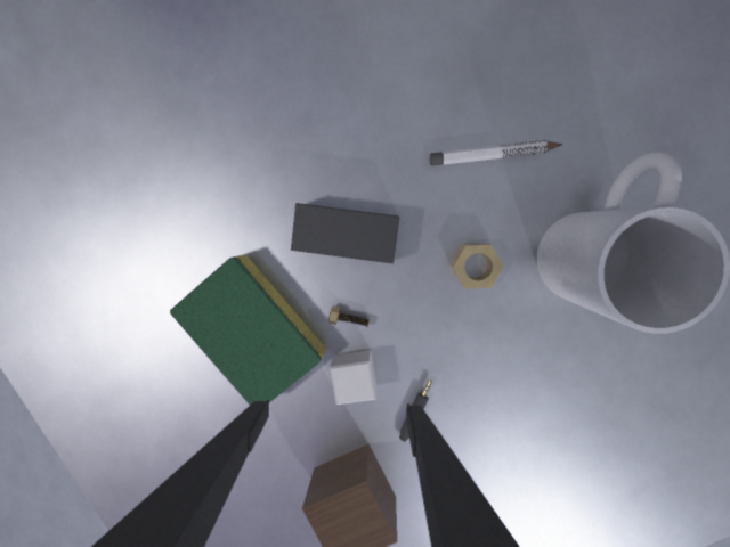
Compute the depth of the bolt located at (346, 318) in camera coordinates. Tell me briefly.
Estimated at 0.33 m.

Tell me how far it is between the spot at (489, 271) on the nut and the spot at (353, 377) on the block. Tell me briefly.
Estimated: 0.129 m.

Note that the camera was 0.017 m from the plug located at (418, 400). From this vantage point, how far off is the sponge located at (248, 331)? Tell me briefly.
Close to 0.315 m.

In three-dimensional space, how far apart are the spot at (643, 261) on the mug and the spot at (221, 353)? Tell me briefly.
0.312 m

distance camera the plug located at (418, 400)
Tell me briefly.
I think there's been a mix-up: it looks like 0.336 m, not 0.017 m.

